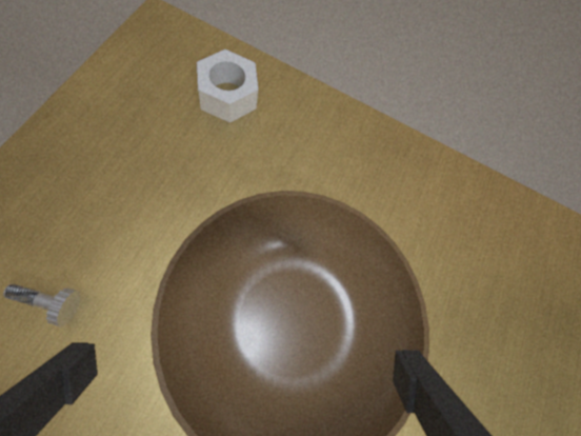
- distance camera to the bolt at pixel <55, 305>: 17 centimeters
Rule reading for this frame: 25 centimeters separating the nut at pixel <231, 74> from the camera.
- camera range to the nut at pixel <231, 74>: 25 centimeters
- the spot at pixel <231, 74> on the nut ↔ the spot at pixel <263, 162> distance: 7 centimeters
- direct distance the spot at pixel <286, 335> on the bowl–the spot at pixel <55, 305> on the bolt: 12.1 centimeters
